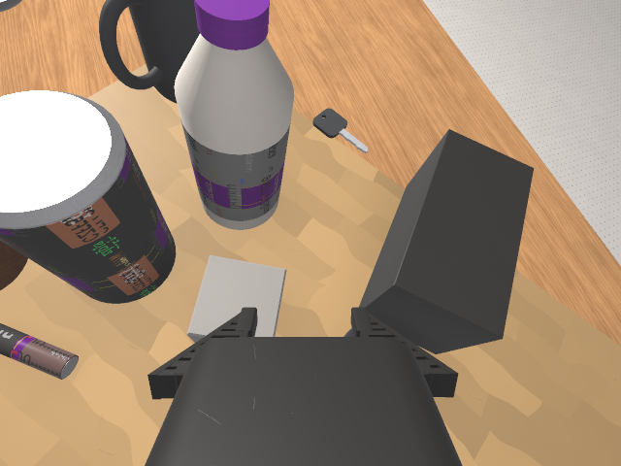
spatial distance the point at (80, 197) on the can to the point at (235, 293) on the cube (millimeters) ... 94
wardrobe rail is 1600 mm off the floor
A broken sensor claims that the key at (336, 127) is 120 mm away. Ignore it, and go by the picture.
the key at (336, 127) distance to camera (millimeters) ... 321
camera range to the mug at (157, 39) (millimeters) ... 254
